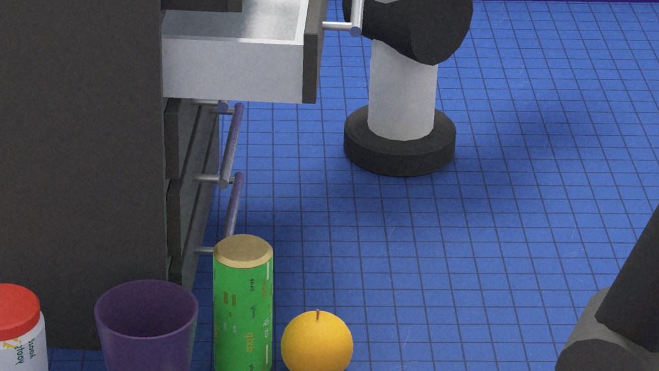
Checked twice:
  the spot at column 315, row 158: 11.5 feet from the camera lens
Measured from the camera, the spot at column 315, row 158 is 11.5 feet away.
